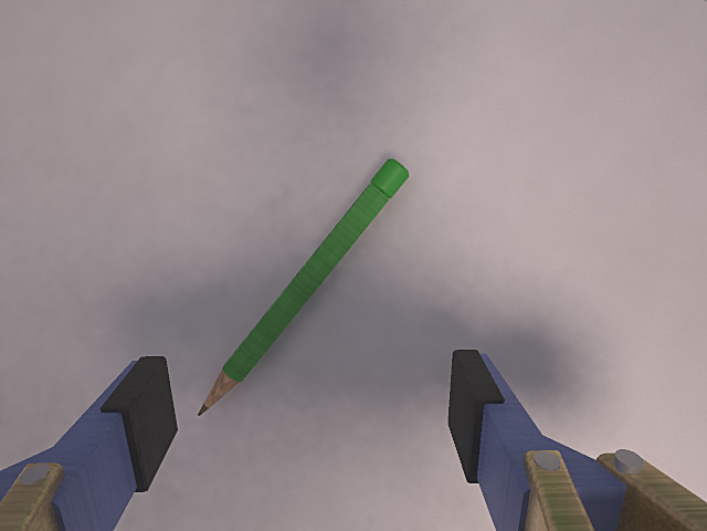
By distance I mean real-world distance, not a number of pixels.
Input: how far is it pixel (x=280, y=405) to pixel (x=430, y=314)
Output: about 64 millimetres
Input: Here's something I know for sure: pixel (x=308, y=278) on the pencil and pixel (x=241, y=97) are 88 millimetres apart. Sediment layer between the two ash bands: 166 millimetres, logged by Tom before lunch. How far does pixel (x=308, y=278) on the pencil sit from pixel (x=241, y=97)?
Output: 88 millimetres
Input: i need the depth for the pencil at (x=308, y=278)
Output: about 164 millimetres
